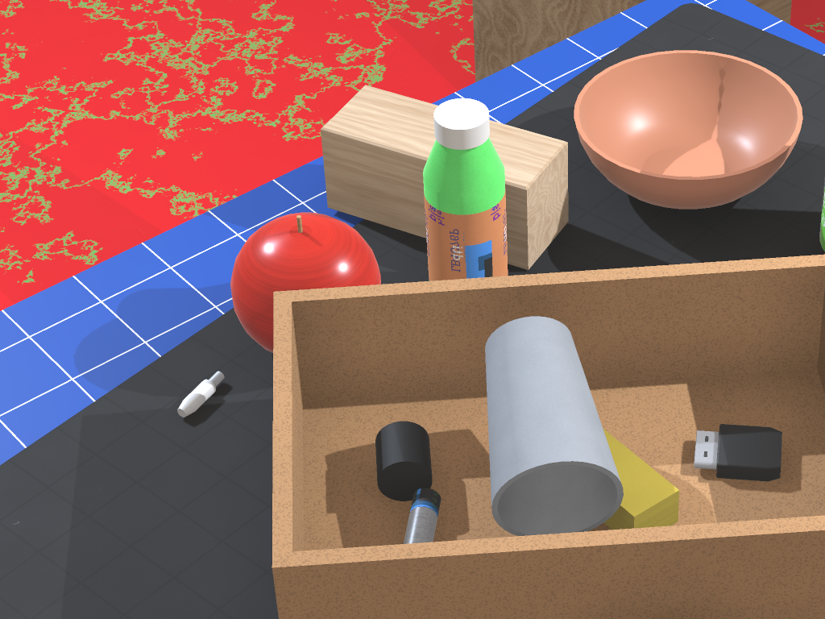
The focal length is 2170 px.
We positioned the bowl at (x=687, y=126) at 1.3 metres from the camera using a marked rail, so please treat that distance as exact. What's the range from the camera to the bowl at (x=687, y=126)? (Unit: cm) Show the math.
Distance from the camera = 130.0 cm (from the question)
There's nothing to calculate: the depth is 130.0 cm.
